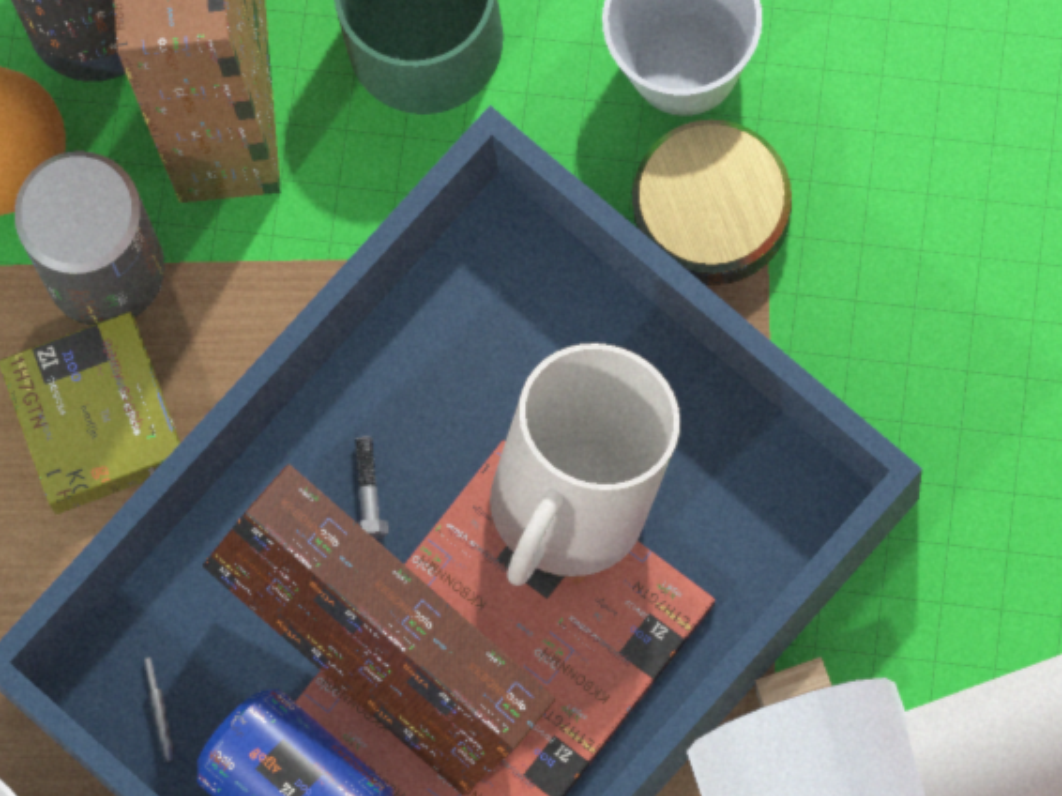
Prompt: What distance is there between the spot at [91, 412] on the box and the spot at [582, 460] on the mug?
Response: 26 cm.

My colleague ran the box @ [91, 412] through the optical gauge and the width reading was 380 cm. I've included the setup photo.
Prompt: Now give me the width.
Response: 380 cm can't be right. It looks like about 8 cm.

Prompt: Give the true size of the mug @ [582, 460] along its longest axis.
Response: 13 cm.

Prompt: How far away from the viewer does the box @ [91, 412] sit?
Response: 284 cm.

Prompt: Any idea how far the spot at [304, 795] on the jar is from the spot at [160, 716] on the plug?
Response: 12 cm.

